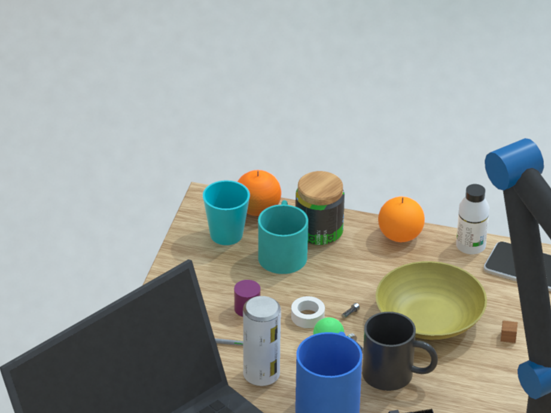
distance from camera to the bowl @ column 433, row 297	3.2 m
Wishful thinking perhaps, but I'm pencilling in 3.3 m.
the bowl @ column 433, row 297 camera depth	3.2 m
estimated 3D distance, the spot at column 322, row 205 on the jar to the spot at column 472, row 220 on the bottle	0.2 m
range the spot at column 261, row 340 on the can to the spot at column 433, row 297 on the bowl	0.3 m
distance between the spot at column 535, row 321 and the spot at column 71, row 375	0.6 m
